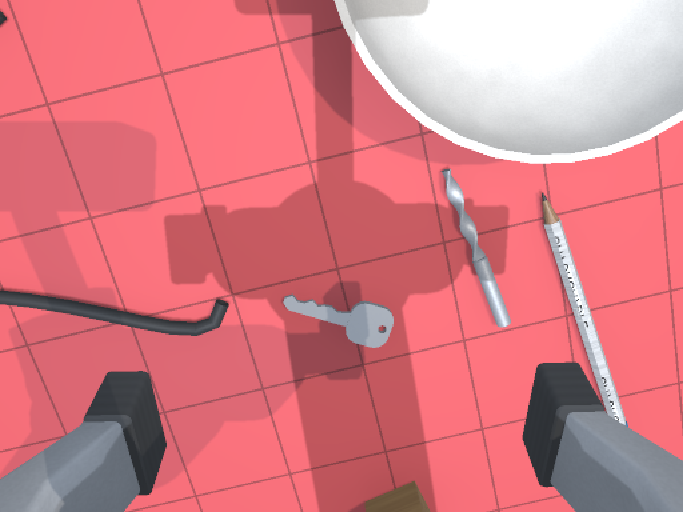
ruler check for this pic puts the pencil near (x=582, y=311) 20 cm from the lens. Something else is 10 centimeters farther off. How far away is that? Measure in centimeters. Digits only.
30
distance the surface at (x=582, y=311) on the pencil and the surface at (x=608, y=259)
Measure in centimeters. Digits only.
2.1
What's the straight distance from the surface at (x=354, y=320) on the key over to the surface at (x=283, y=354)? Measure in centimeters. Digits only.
3
